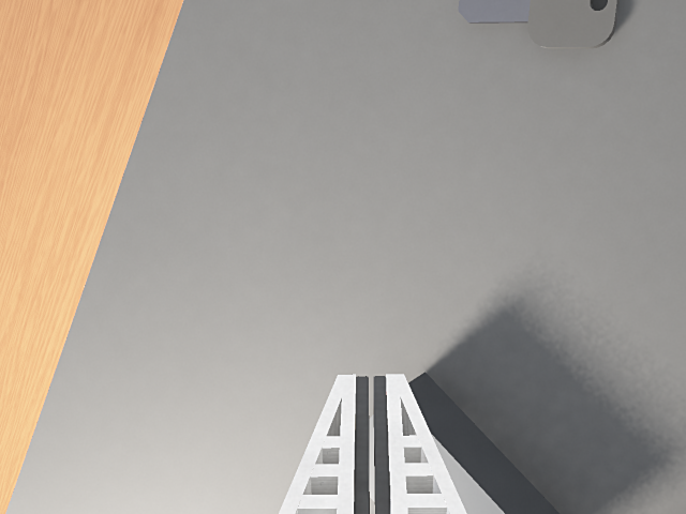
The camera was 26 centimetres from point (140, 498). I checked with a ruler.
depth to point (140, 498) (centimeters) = 26
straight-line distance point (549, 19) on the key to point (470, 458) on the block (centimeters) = 10.9
